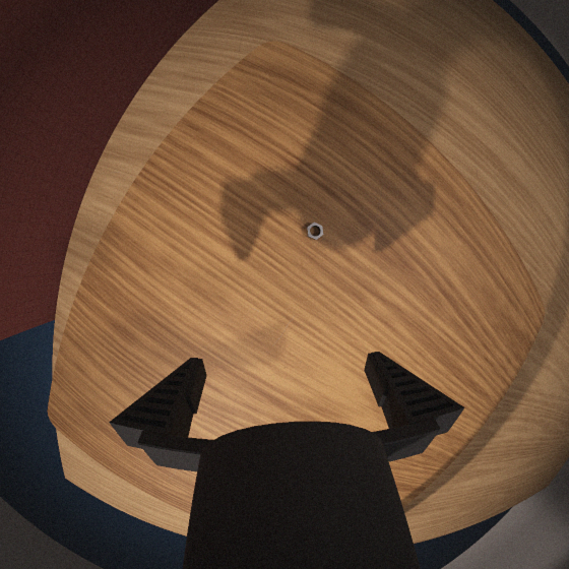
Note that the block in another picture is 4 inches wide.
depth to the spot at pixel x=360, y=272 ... 6 inches
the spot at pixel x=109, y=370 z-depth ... 6 inches
